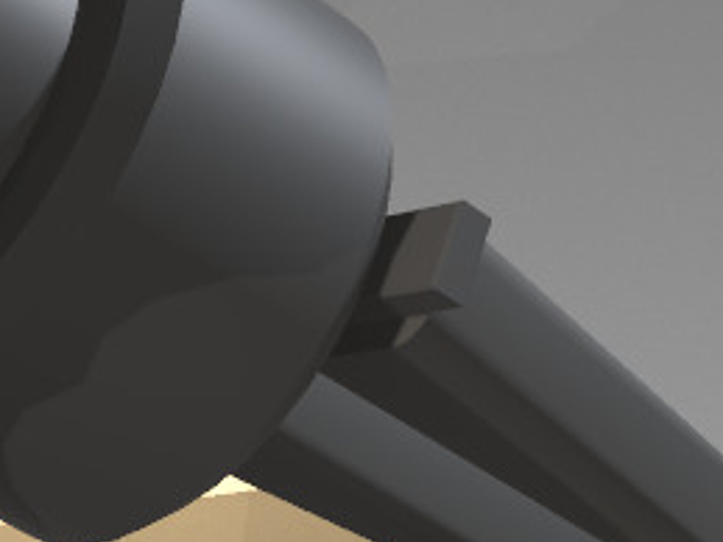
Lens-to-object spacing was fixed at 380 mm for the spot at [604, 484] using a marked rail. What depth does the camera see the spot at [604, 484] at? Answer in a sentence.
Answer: The camera depth at the spot at [604, 484] is 380 mm.
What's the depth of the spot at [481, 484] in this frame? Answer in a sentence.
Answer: The spot at [481, 484] sits 430 mm from the camera.
